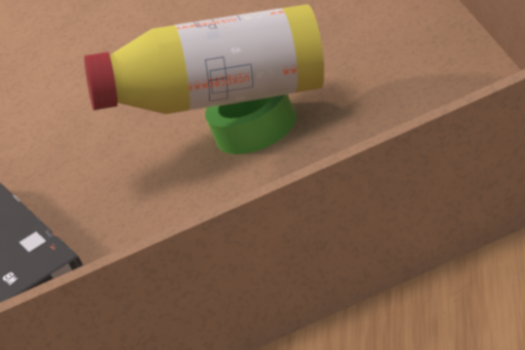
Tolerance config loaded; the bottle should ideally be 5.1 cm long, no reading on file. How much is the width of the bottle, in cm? 4.6 centimetres
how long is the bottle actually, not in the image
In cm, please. 12.6 centimetres
